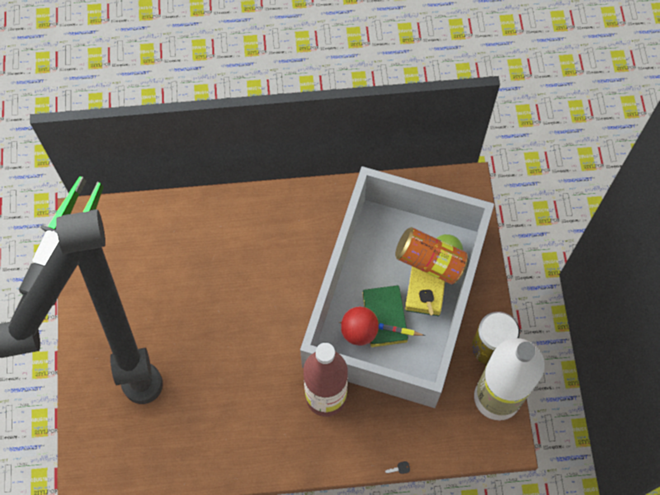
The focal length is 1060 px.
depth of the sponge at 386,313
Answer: The depth is 202 cm.
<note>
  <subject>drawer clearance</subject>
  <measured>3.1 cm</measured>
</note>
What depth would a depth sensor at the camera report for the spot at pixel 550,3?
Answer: That's 322 cm.
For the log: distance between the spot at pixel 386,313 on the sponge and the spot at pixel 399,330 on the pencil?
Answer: That's roughly 5 cm.
